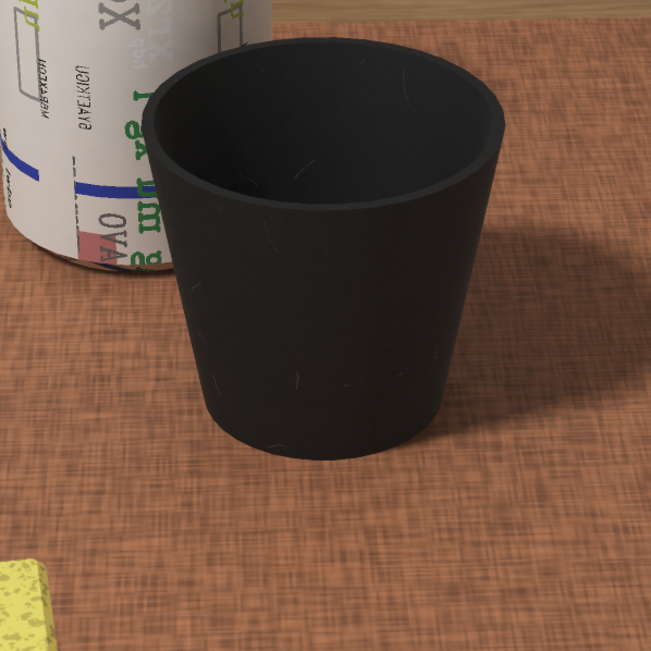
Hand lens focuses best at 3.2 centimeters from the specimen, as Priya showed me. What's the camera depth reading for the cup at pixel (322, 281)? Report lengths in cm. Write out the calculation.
Physical size ≈ 8.1 cm
Endpoints: (176, 280), (486, 208)
Apparent size = √((486 - 176)² + (280 - 208)²) = 318 px
Focal length ≈ 2650 px
Distance = focal length · physical size / apparent size = 2650 · 8.1 / 318 = 67.5 cm
